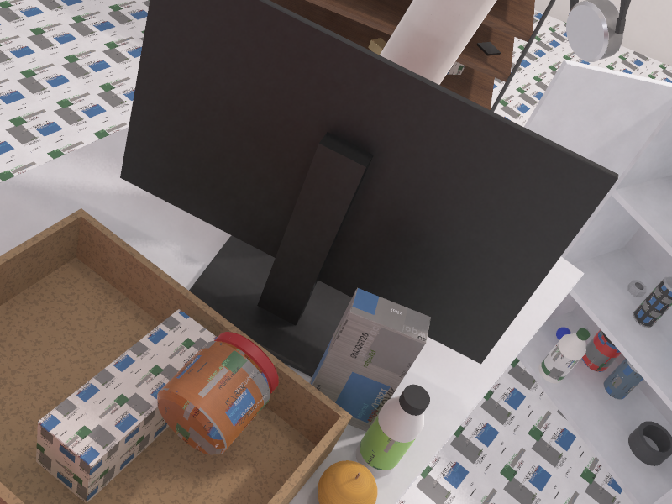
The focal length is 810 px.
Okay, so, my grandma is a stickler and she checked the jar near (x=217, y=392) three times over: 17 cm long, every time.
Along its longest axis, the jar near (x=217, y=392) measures 17 cm.
